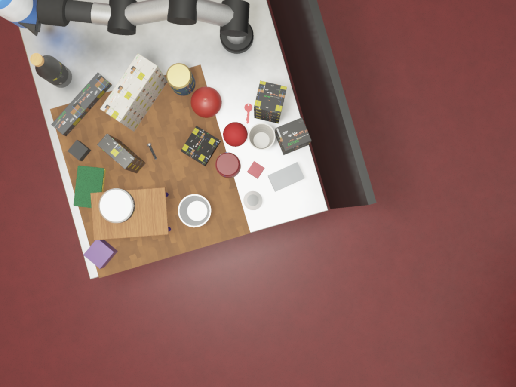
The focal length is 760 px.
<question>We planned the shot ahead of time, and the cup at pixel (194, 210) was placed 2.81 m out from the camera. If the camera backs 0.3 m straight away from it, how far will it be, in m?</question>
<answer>3.11 m</answer>
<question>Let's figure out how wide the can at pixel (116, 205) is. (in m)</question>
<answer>0.12 m</answer>
